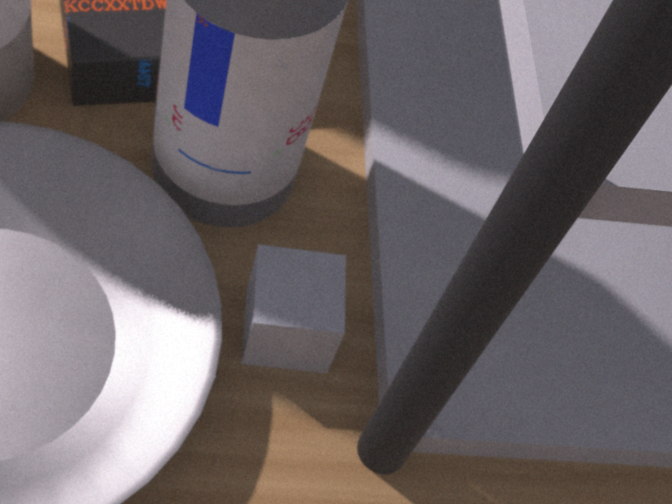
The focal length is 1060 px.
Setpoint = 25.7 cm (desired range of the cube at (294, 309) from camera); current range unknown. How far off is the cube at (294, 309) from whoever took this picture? Depth: 34.6 cm.
